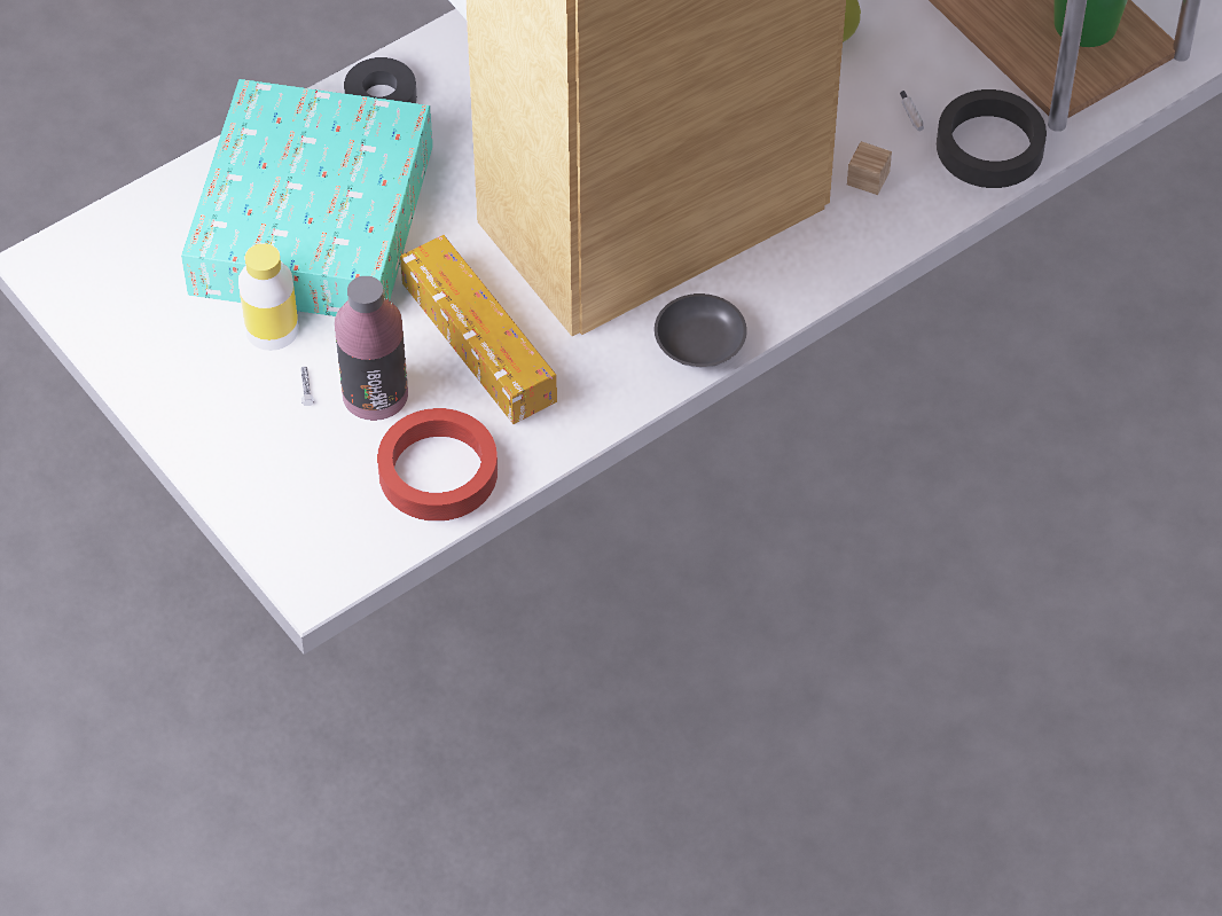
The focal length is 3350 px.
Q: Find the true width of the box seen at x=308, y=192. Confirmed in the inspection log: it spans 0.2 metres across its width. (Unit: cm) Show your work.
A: Real size = 20.0 cm (your figure)
So the width is 20.0 cm.
